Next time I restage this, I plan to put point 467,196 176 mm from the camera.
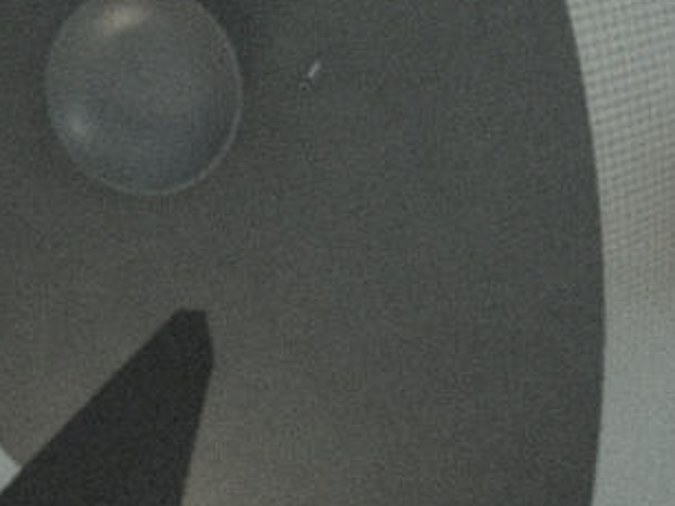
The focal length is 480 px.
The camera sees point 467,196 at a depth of 391 mm.
